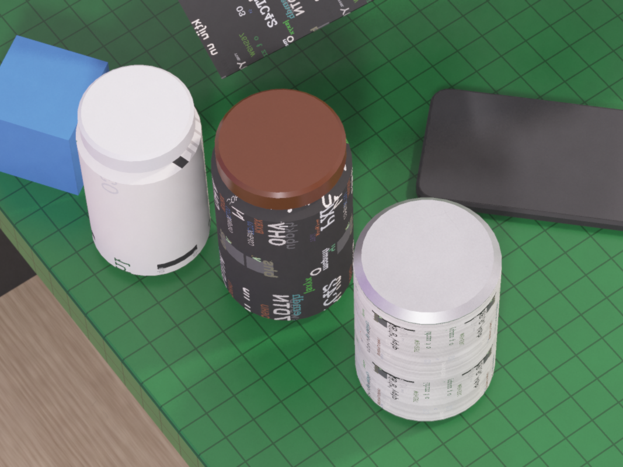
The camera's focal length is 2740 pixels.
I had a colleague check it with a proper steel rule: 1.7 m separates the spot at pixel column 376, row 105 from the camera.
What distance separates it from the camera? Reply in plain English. No need to estimate: it's 1.7 m.
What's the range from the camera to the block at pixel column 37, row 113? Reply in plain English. 1.63 m.
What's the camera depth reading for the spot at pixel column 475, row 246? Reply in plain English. The camera is 1.5 m from the spot at pixel column 475, row 246.
